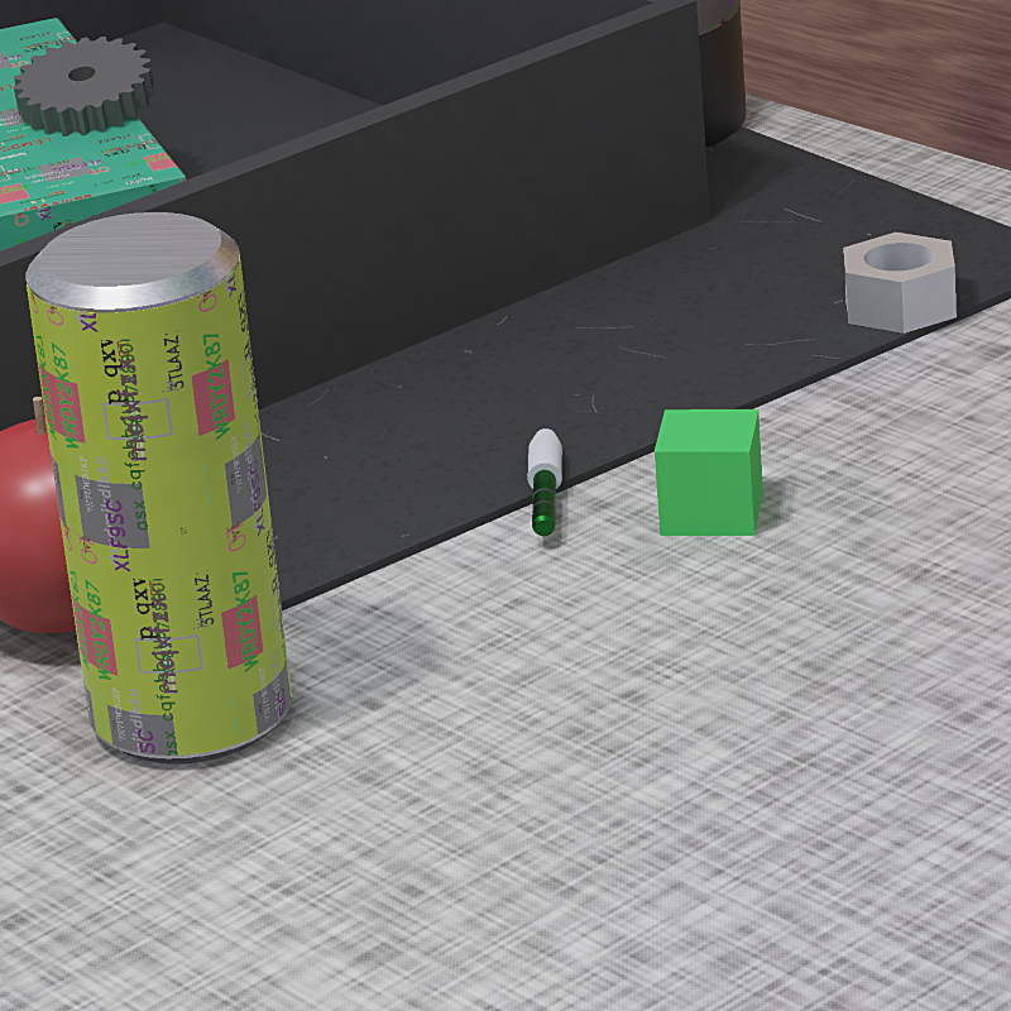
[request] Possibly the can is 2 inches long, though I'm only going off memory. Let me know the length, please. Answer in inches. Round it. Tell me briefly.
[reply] The longest visible dimension of the can is 6 inches.
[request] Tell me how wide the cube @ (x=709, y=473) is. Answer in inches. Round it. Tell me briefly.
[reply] In reality, the cube @ (x=709, y=473) is 1 inch wide.
